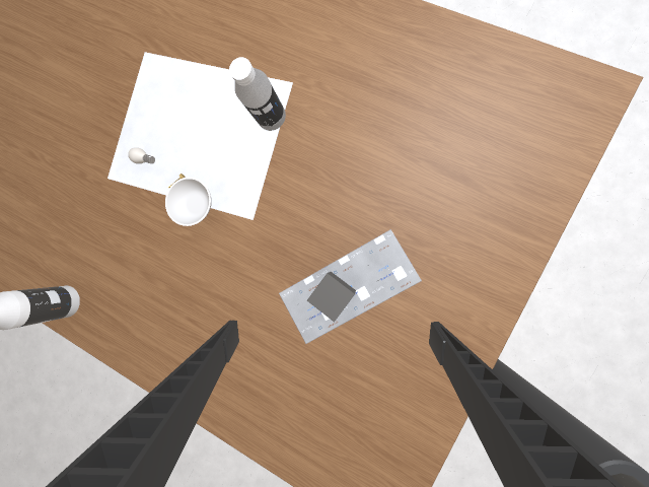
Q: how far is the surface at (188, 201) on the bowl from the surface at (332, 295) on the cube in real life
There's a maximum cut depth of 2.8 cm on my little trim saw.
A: 33.4 cm
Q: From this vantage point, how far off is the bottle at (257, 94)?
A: 39.6 cm
